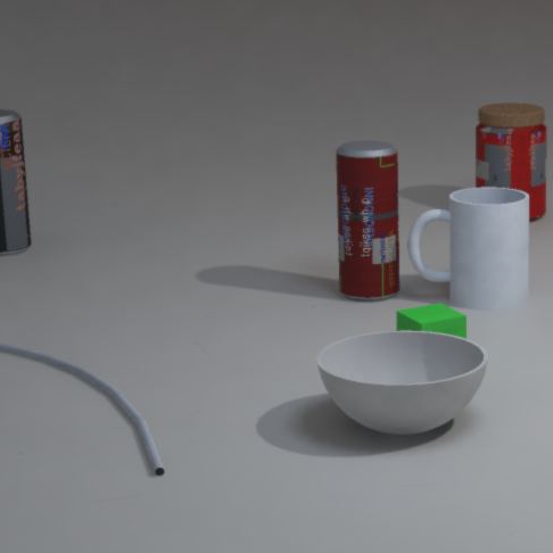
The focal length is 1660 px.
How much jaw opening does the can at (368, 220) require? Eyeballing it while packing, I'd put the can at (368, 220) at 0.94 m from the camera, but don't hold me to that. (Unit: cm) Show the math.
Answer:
Depth ≈ 143.7 cm
Opposite edges: (338, 221), (397, 220)
Span in pixels = √((397 − 338)² + (221 − 220)²) = 59 px
True span = depth × span in pixels / focal length = 143.7 × 59 / 1660 = 5.1 cm
